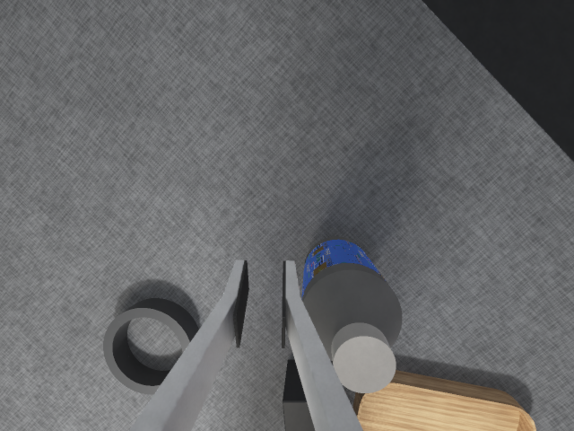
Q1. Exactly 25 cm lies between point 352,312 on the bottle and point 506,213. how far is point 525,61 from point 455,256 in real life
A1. Roughly 118.8 cm.

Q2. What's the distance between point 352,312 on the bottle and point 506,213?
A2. 25 cm.

